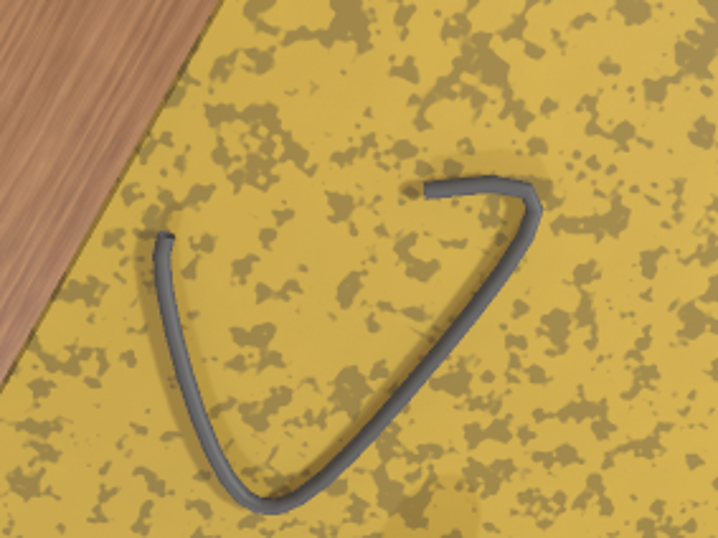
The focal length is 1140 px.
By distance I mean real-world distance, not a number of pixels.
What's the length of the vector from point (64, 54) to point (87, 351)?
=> 93.8 cm
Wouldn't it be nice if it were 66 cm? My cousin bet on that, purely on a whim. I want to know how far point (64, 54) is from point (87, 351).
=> 93.8 cm
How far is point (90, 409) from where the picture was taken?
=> 40.9 cm
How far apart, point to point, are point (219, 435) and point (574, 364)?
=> 12.9 cm
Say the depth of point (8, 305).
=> 137.4 cm
